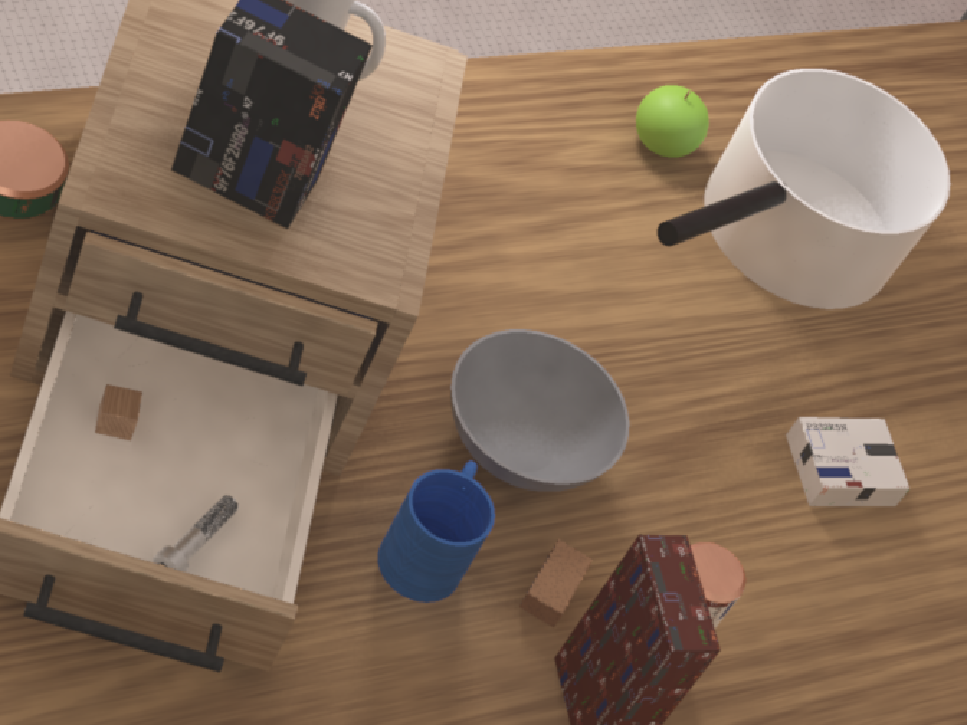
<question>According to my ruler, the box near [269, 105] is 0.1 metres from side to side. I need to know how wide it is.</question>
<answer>0.1 metres</answer>
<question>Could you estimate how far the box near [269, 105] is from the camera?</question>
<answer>It's 1.5 metres away.</answer>
